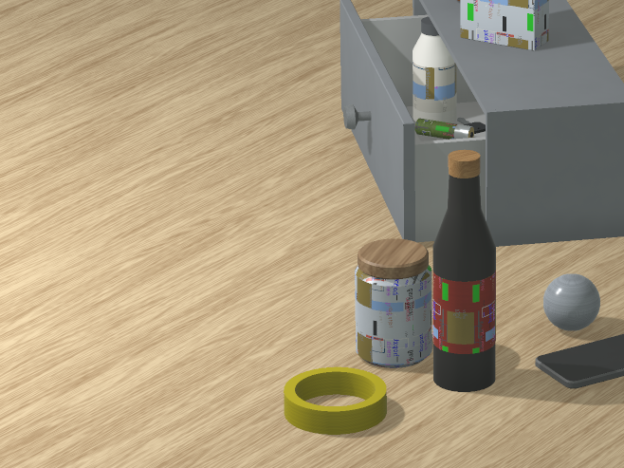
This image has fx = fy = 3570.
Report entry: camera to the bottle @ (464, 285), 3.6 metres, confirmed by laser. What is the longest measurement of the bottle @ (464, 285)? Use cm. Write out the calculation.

Distance from the camera ≈ 360.0 cm (given)
Edge pixels: (464, 150), (464, 391)
Apparent span = 391 - 150 = 241 px
Actual span = distance from the camera · apparent span / focal length = 360.0 · 241 / 3570 = 24.3 cm
